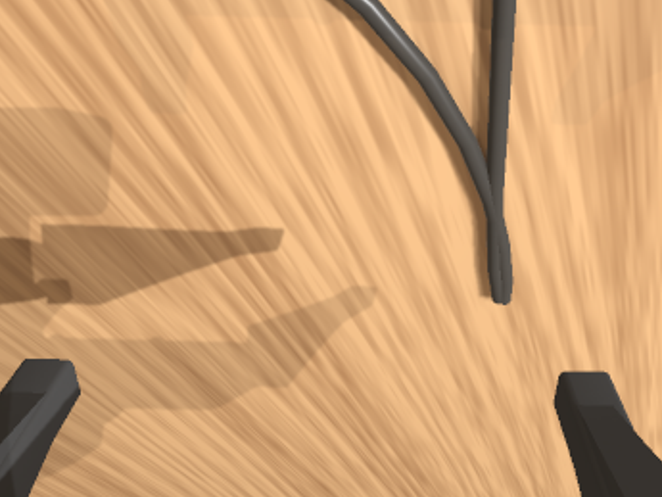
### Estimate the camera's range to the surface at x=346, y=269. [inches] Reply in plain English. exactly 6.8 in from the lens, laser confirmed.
6.8 in, going by the figure you gave.

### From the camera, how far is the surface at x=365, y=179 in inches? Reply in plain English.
Depth: 5.8 in.

